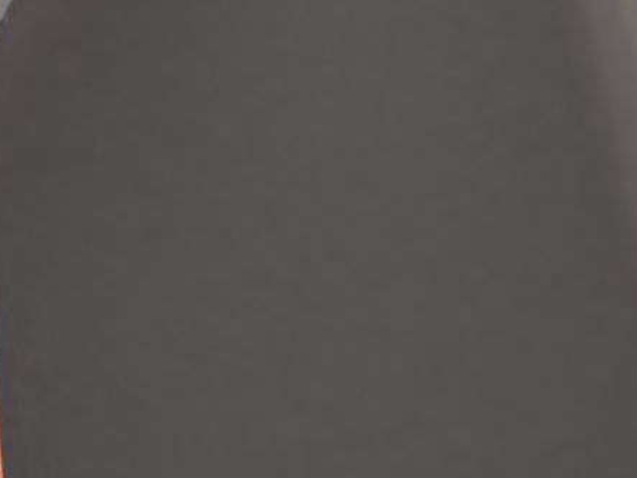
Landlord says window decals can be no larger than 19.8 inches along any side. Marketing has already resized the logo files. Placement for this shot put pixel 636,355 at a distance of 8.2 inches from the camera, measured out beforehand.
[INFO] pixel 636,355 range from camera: 8.2 inches
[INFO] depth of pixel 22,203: 8.4 inches
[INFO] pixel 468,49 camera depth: 7.6 inches
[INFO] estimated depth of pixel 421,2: 7.5 inches
